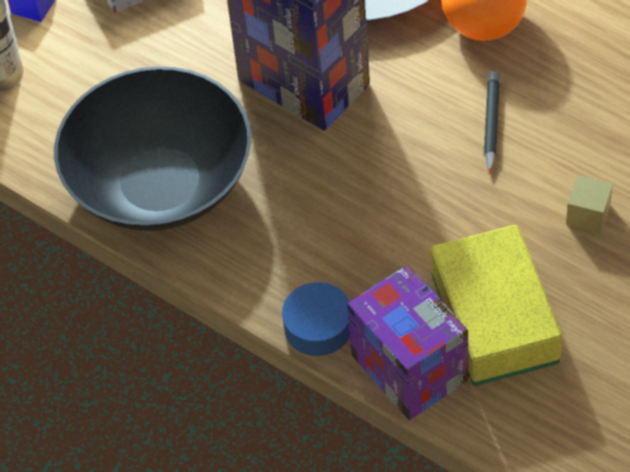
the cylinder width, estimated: 0.05 m
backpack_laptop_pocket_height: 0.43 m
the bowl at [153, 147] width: 0.16 m
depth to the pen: 1.76 m
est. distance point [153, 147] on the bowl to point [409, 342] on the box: 0.33 m
